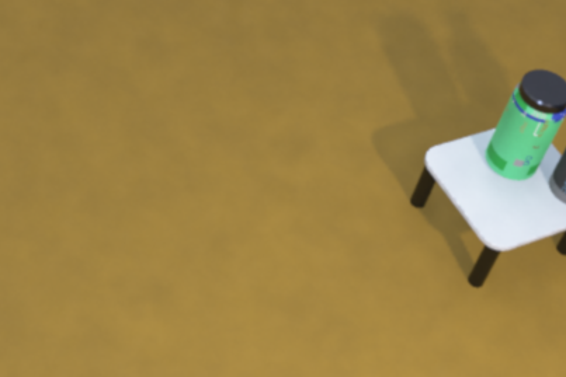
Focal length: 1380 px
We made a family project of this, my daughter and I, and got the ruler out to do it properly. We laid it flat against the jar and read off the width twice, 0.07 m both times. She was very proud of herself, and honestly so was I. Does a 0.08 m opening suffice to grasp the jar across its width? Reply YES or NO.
YES
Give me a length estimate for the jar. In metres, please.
0.15
